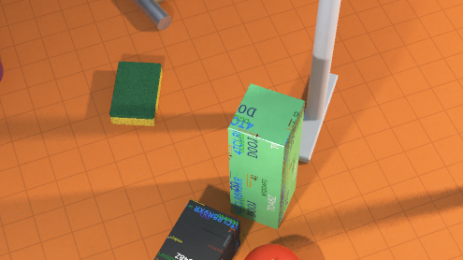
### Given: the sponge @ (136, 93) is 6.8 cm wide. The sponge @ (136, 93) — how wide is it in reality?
The span of the sponge @ (136, 93) from edge to edge is 6.8 cm.

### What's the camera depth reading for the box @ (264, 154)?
The z-distance from the camera to the box @ (264, 154) is 92.7 cm.

